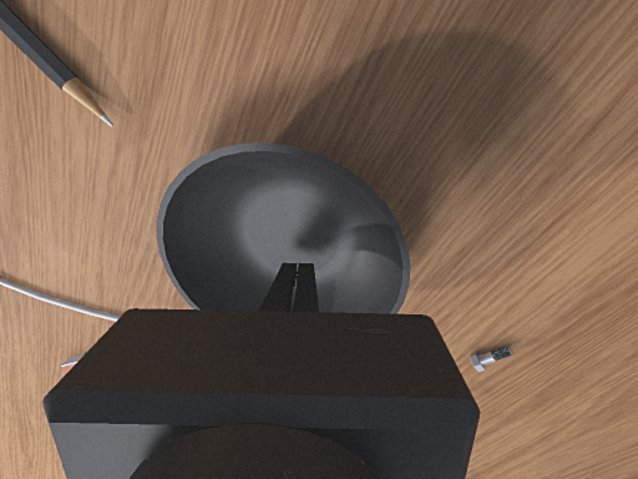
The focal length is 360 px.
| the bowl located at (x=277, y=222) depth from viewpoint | 17.7 centimeters. |
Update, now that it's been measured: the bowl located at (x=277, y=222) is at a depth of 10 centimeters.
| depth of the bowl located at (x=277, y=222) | 10 centimeters. |
